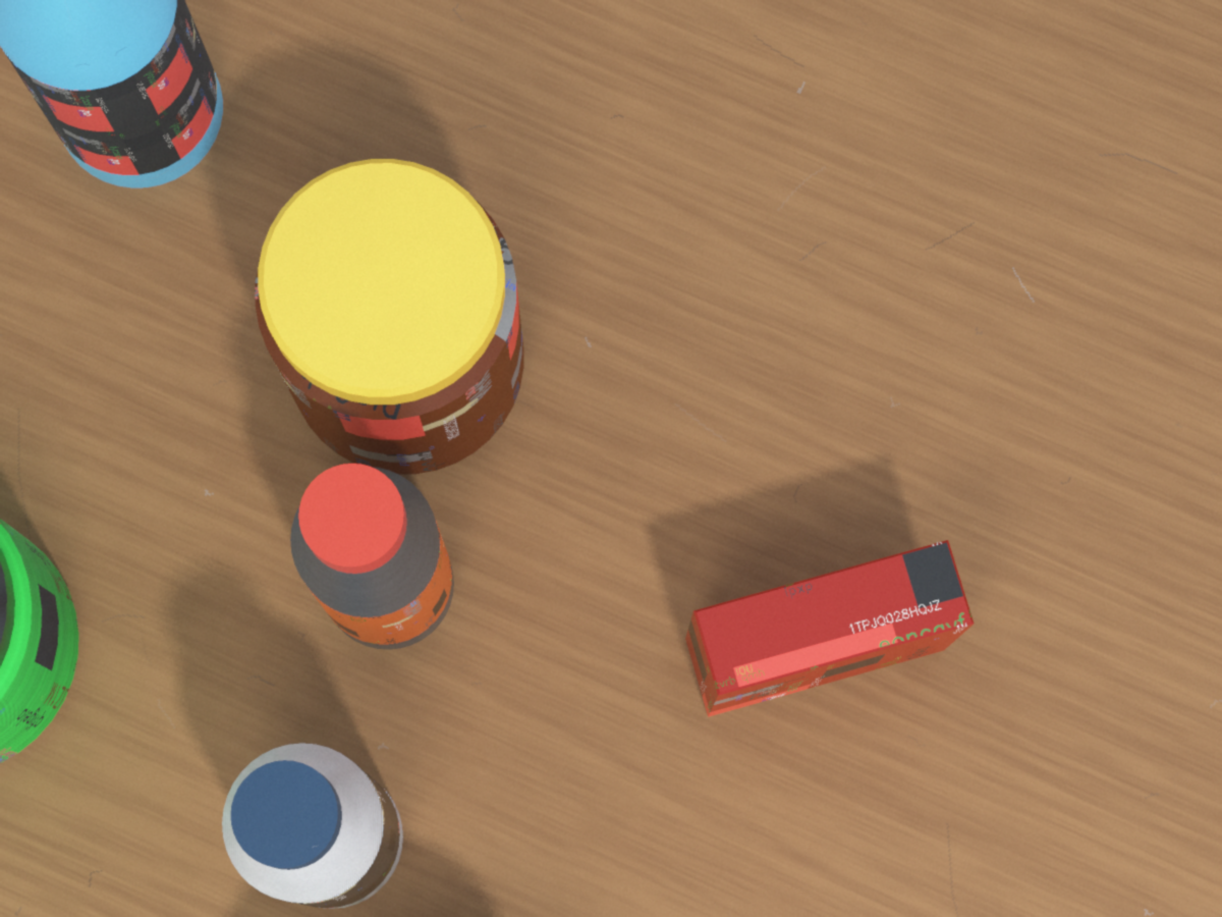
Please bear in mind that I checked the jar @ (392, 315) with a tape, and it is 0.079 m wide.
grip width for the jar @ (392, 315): 0.079 m
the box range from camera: 0.794 m
